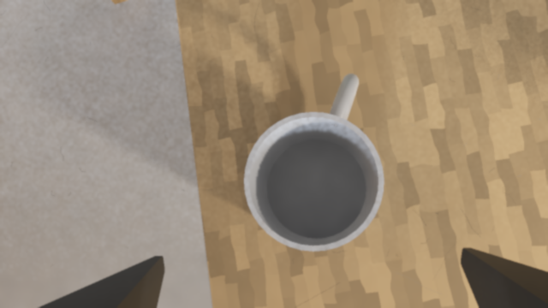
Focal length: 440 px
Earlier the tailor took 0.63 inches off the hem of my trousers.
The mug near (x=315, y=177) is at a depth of 12.9 inches.
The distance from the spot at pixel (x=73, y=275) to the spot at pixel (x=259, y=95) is 7.9 inches.
